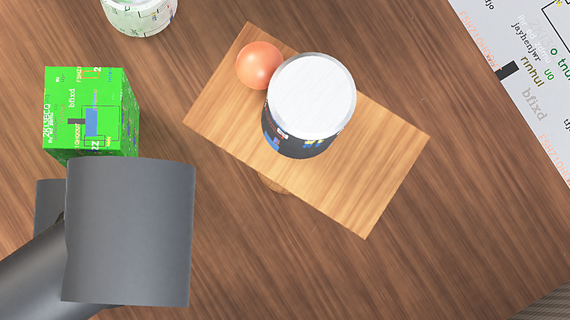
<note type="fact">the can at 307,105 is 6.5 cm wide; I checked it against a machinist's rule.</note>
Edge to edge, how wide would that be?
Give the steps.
Physical size: about 6.5 cm (given)
So the width is 6.5 cm.
